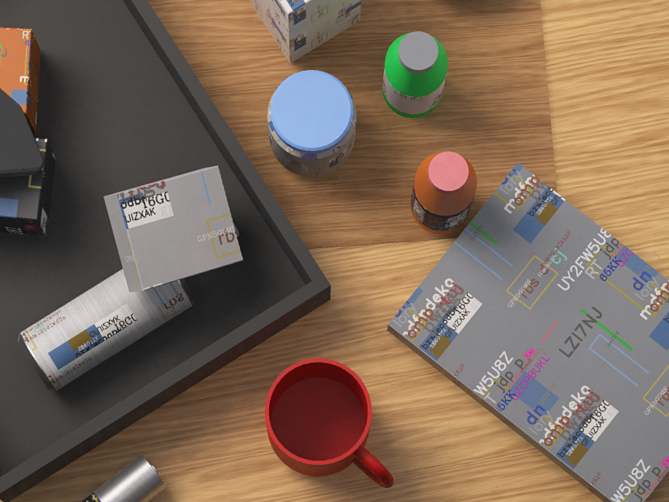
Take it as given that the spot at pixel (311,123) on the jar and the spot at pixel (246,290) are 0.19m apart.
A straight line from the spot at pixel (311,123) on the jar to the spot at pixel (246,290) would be 0.19m long.
